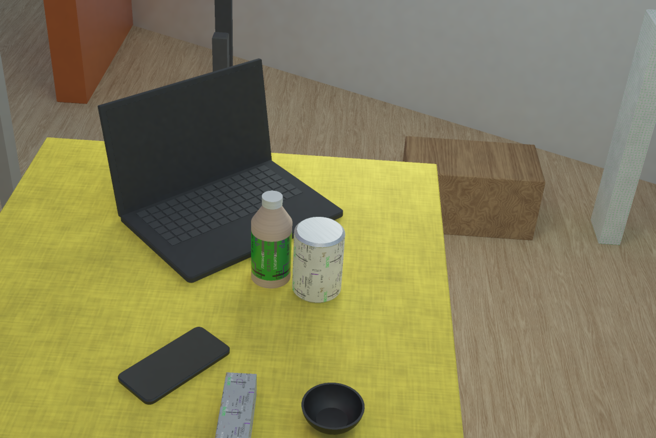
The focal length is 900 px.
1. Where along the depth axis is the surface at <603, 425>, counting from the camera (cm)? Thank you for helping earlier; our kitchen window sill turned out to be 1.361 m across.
238 centimeters, roughly.
